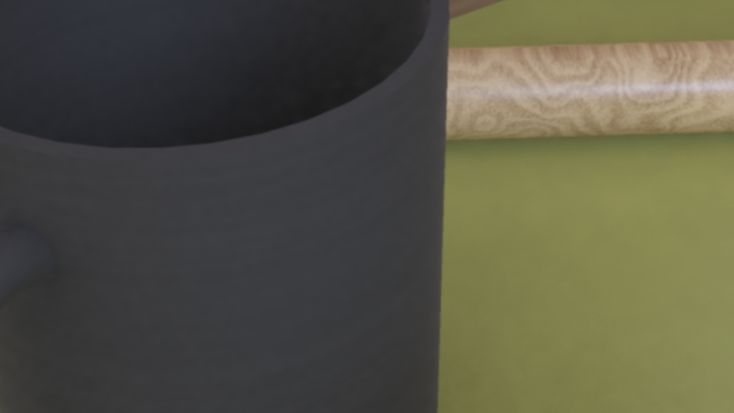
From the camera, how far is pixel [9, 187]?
About 18 cm
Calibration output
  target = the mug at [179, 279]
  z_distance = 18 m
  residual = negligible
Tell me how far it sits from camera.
That 18 m doesn't fit this picture. I'd estimate 18 cm.
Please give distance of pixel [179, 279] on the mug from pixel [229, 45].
About 8 cm
